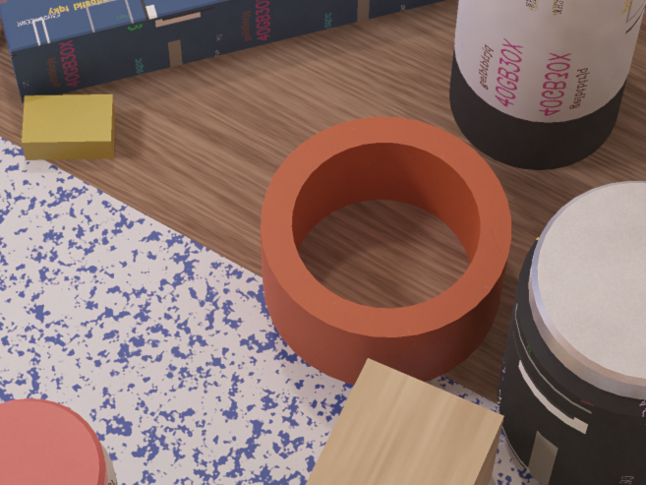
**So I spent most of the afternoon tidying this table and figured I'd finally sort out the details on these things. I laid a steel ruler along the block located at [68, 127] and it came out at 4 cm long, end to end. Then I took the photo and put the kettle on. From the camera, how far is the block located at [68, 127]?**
87.3 cm

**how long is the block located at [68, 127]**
4 cm

